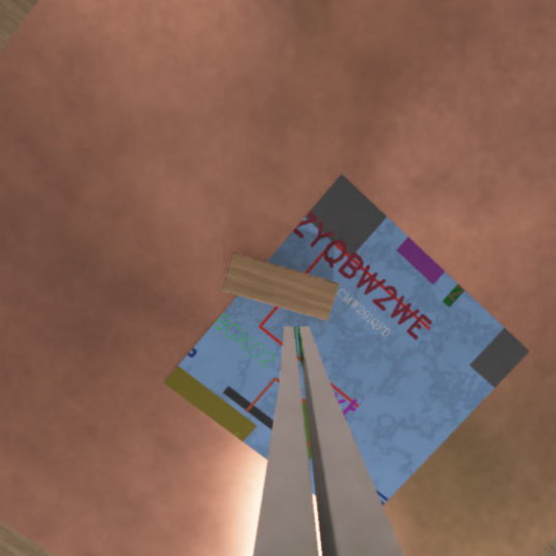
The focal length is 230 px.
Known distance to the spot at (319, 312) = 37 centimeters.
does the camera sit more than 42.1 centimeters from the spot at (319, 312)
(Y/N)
N

